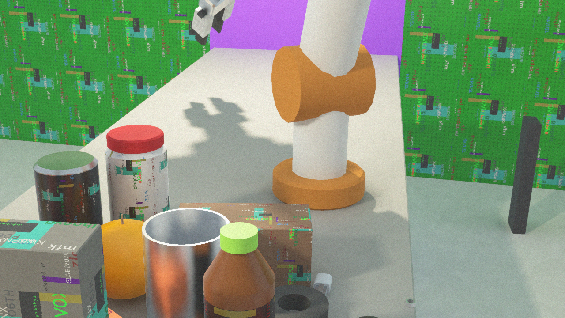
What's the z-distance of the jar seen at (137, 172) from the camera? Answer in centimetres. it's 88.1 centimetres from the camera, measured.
88.1
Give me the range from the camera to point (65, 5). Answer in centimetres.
397.4
